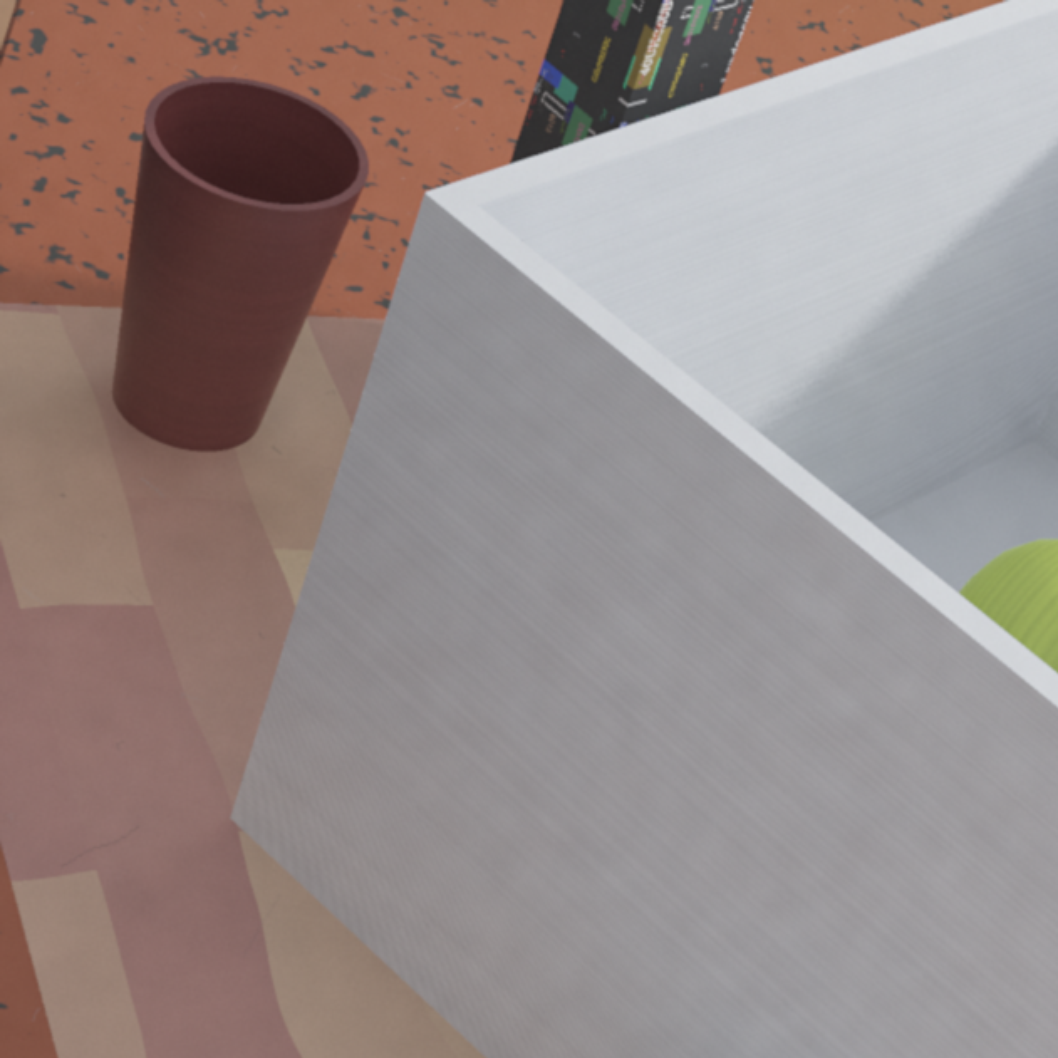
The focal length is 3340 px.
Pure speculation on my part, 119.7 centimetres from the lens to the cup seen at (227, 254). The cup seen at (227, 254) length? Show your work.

Distance from the camera ≈ 106.1 cm
Edge pixels: (219, 450), (263, 82)
Size in pixels = √((263 - 219)² + (450 - 82)²) = 371 px
Physical size = distance from the camera × size in pixels / focal length = 106.1 × 371 / 3340 = 11.8 cm
